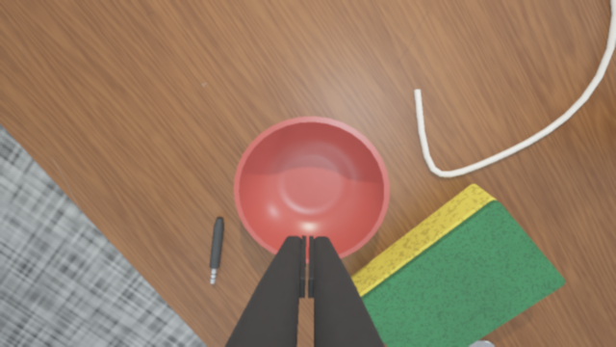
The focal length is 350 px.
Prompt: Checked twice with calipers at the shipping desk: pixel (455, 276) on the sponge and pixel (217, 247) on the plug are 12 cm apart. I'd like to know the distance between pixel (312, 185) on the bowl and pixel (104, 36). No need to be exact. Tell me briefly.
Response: The 3D distance between pixel (312, 185) on the bowl and pixel (104, 36) comes to 12 cm.

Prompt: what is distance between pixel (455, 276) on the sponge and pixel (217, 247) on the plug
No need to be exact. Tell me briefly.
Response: Between pixel (455, 276) on the sponge and pixel (217, 247) on the plug, the distance is 12 cm.

